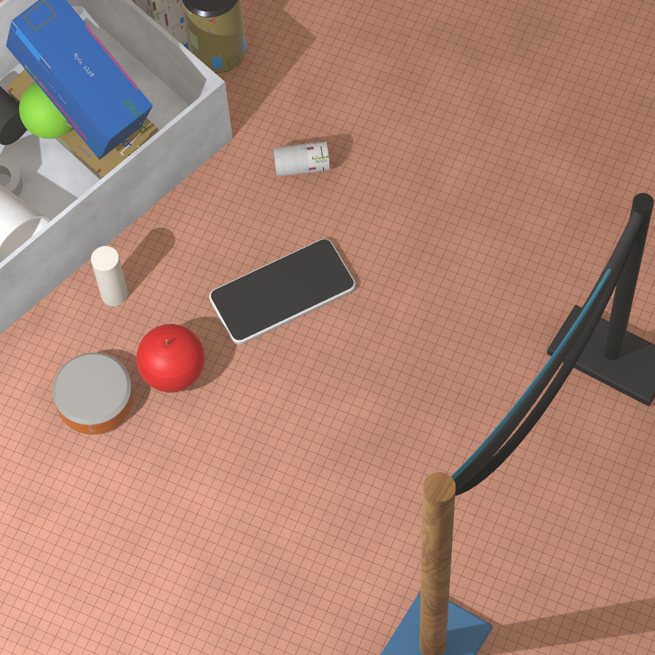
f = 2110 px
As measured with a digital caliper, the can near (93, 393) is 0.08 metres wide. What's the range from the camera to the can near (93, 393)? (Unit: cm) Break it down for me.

Actual size ≈ 8.0 cm (as stated)
Edges: (56, 405), (130, 381)
Apparent size = √((130 − 56)² + (405 − 381)²) = 78 px
Depth = focal length × actual size ÷ apparent size = 2110 × 8.0 ÷ 78 = 216.4 cm
